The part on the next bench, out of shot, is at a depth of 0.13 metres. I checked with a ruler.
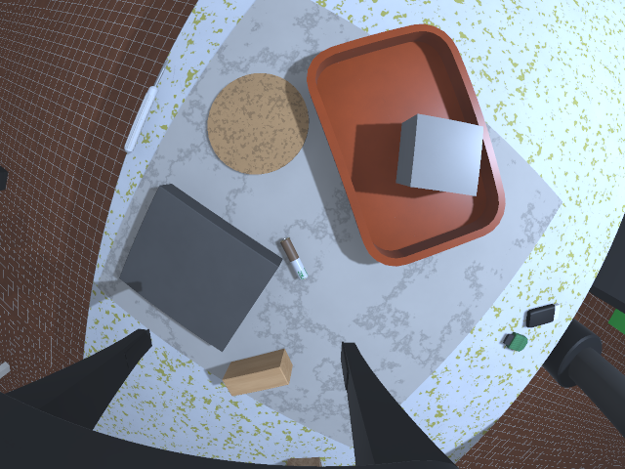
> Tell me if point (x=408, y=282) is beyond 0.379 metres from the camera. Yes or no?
no
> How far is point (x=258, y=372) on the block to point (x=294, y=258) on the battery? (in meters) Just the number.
0.129
